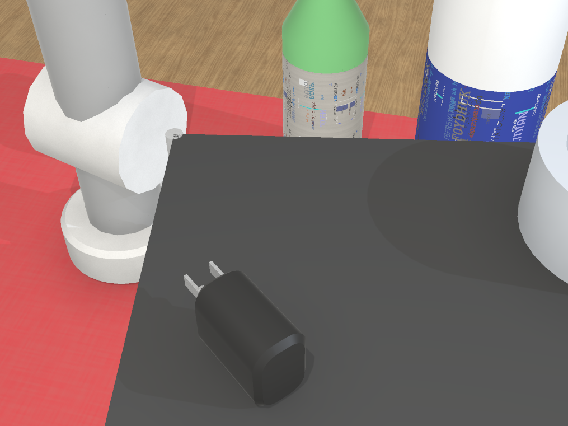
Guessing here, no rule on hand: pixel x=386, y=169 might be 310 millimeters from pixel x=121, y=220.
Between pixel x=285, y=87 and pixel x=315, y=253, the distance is 270 millimeters.
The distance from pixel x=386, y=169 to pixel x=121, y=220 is 227 millimeters.
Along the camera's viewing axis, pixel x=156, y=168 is 539 millimeters out.
